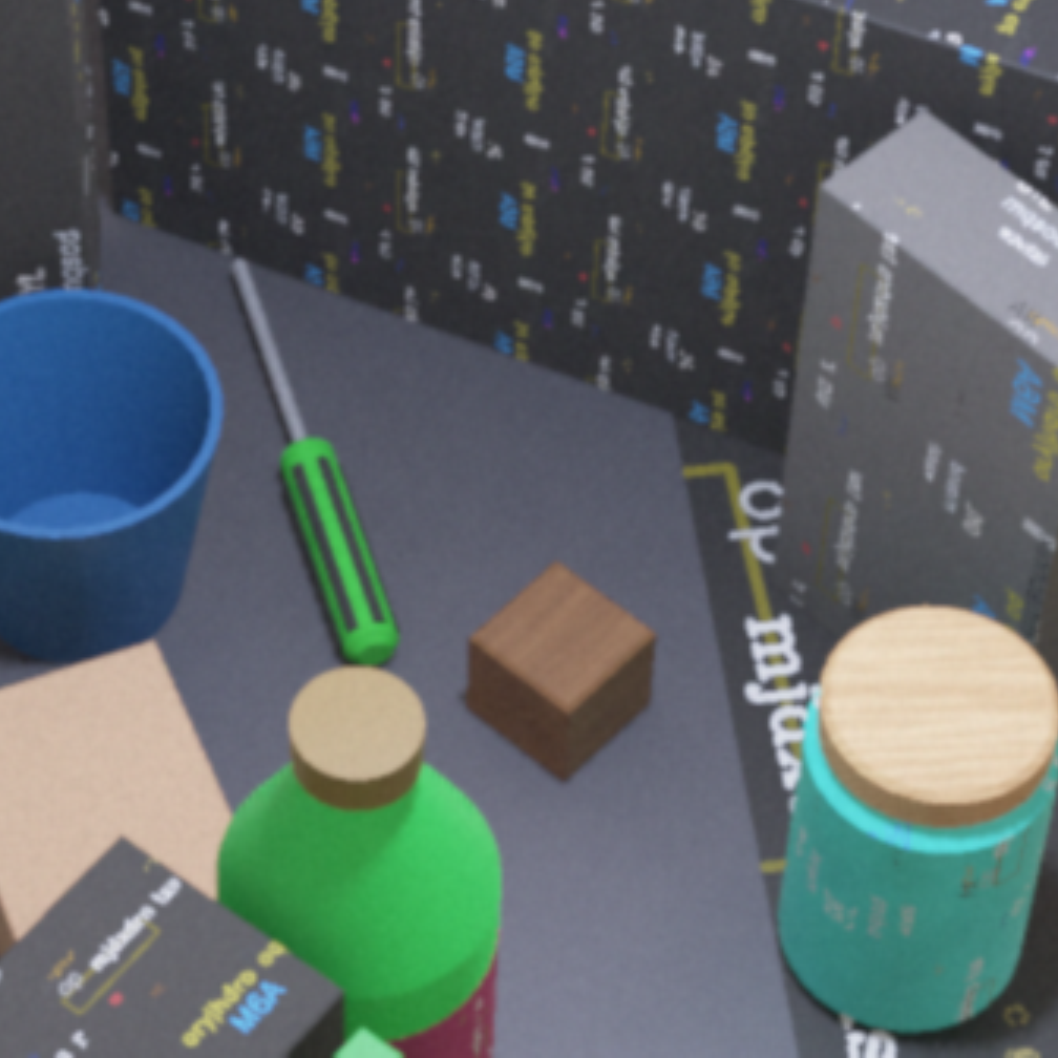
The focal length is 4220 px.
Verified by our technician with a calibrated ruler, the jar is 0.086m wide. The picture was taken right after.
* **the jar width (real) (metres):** 0.086
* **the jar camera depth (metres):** 1.438
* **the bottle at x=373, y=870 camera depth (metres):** 1.319
